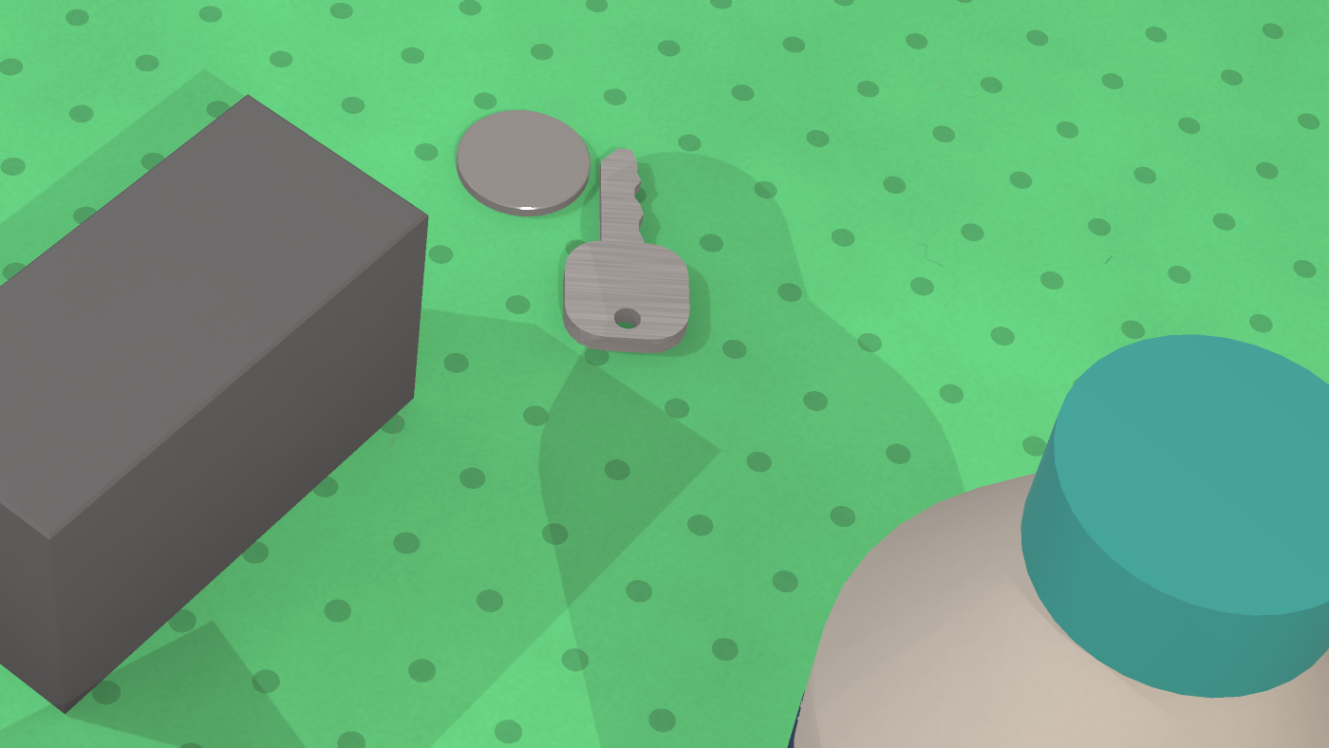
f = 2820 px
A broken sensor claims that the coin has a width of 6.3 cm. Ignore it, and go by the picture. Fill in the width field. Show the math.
Distance ≈ 43.6 cm
Opposite edges: (457, 163), (589, 163)
Span in the image = 589 - 457 = 132 px
True span = distance * span in the image / focal length = 43.6 * 132 / 2820 = 2.0 cm
